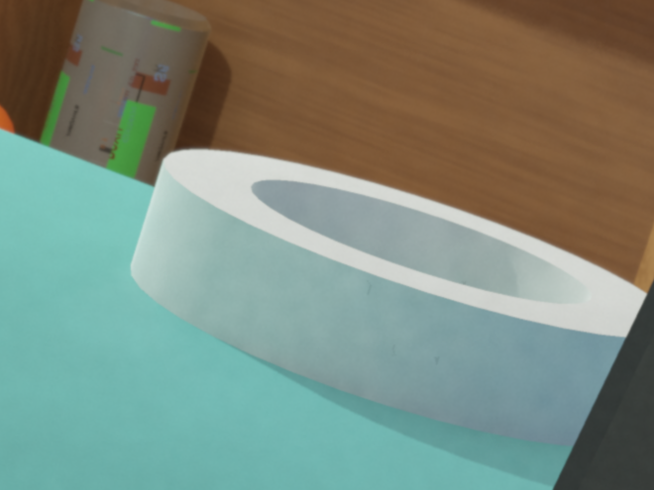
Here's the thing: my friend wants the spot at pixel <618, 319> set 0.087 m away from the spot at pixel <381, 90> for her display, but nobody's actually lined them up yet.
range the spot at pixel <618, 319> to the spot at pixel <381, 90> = 1.205 m.
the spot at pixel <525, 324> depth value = 0.644 m.
